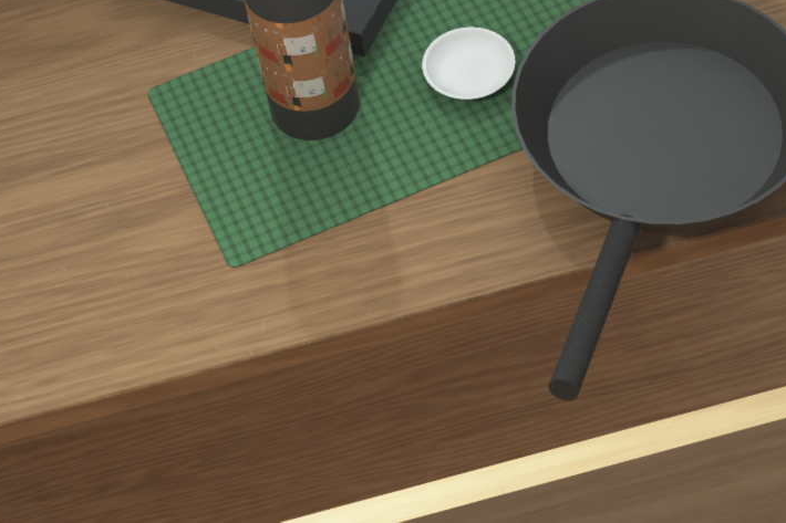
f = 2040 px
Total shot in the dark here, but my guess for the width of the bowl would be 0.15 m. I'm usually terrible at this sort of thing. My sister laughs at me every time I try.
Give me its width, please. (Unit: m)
0.08 m
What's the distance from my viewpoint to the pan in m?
1.65 m
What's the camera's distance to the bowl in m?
1.72 m
